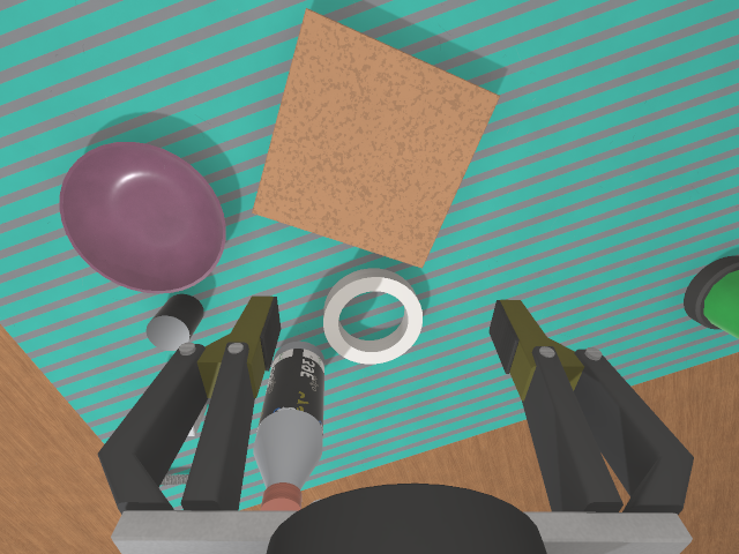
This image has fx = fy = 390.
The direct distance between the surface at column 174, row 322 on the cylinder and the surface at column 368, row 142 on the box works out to 0.249 meters.
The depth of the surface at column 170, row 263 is 0.391 meters.
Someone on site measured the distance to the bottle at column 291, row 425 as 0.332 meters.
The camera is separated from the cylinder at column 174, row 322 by 0.375 meters.
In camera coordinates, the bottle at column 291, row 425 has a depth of 0.332 meters.
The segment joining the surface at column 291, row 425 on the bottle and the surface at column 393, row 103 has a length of 0.288 meters.
